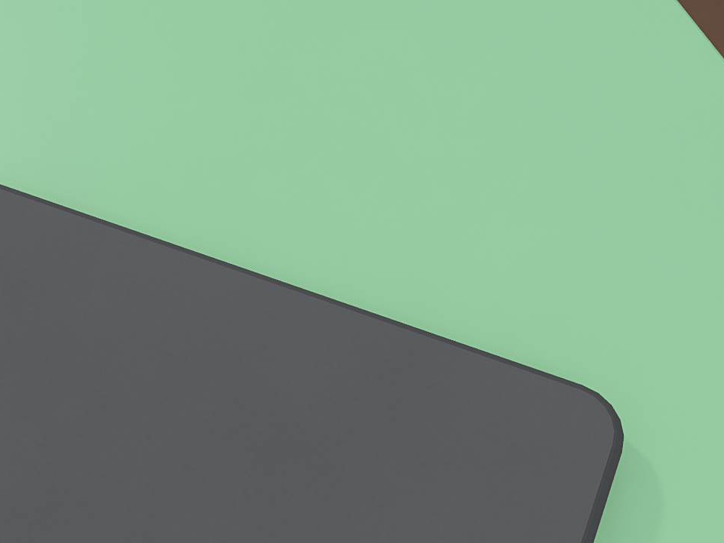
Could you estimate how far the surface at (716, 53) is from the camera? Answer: Looks like 274 millimetres.
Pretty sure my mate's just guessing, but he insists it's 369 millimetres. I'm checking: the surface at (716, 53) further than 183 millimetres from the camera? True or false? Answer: True.
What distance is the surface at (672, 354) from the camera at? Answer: It's roughly 232 millimetres from the lens.
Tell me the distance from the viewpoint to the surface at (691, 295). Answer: I'd estimate 239 millimetres.
